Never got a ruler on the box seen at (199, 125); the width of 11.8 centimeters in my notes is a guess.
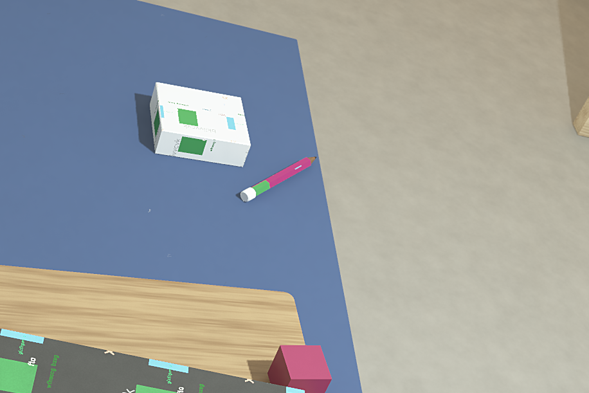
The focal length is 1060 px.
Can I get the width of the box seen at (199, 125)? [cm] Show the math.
Depth: about 98.2 cm
Opposite edges: (151, 117), (247, 132)
Span in the image = sqrt((247 - 151)^2 + (132 - 117)^2) = 97 px
Real span = depth * span in the image / focal length = 98.2 * 97 / 1060 = 9.0 cm
